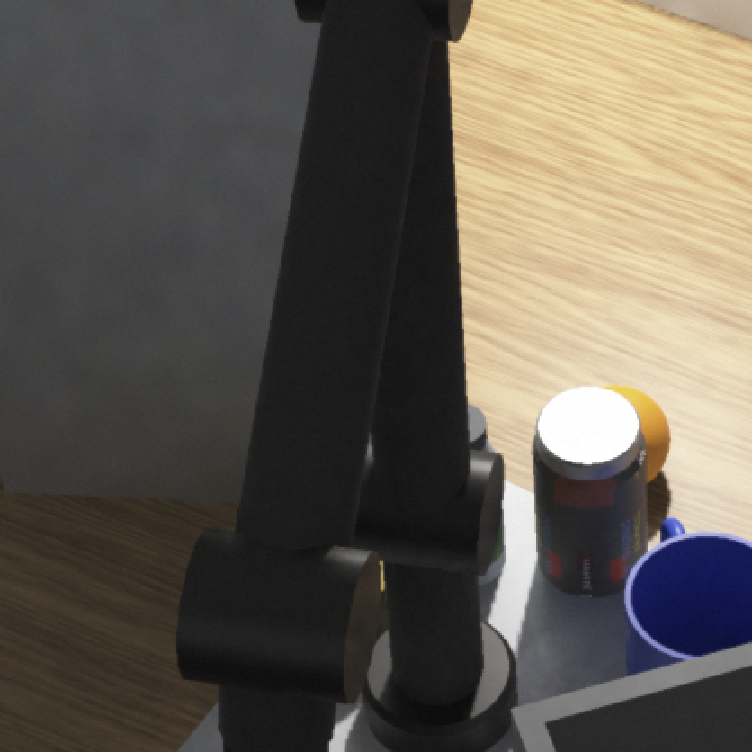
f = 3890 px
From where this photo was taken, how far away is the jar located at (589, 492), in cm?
Approximately 217 cm.
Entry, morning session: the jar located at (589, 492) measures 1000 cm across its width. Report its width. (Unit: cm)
1000 cm can't be right. It looks like about 6 cm.
